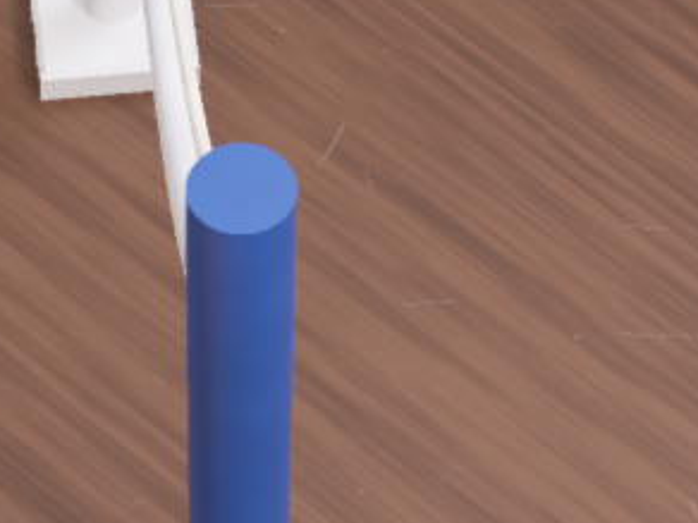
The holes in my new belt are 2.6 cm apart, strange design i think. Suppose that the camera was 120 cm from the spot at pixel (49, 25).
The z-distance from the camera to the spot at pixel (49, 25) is 120 cm.
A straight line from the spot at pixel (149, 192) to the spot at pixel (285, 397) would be 37.2 cm long.
